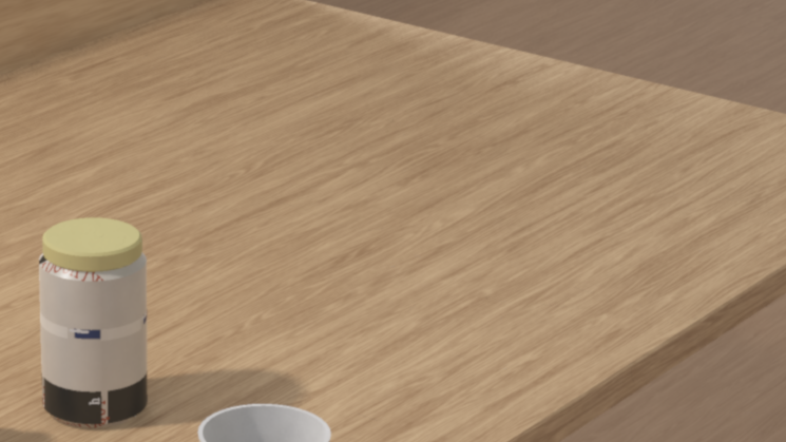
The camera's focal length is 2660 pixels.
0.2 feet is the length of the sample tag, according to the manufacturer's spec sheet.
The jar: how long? approximately 0.5 feet
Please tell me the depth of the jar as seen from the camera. approximately 6.4 feet
